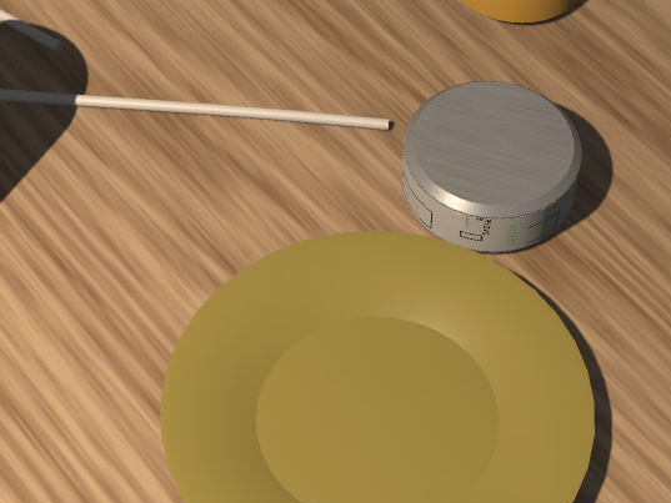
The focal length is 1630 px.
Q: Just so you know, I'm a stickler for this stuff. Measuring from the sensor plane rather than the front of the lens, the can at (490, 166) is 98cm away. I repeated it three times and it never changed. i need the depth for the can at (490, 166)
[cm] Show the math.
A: Distance from the camera = 98.0 cm (given)
Answer: 98.0 cm
